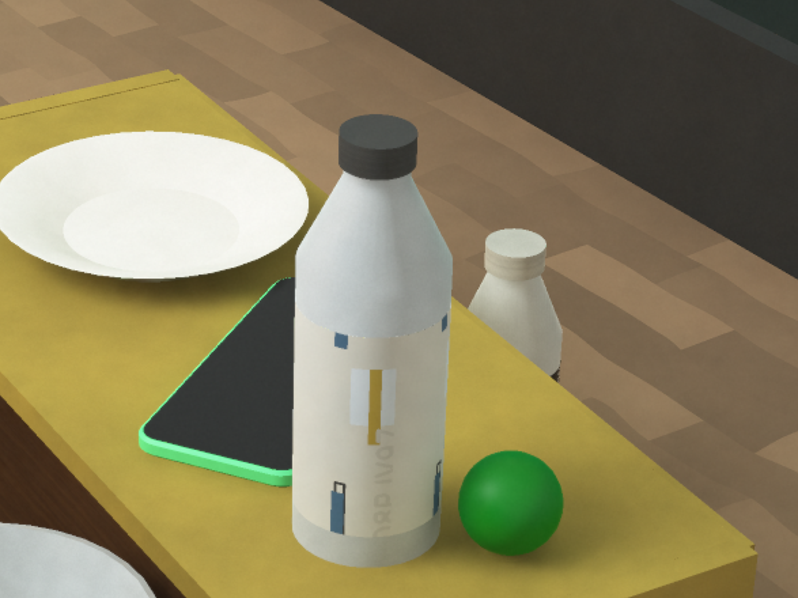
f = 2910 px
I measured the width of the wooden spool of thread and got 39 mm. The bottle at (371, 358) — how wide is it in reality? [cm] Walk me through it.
Depth ~ 113.9 cm
Edge pixels: (295, 339), (449, 342)
Apparent size = sqrt((449 - 295)**2 + (342 - 339)**2) = 154 px
Physical size = depth * apparent size / focal length = 113.9 * 154 / 2910 = 6.0 cm
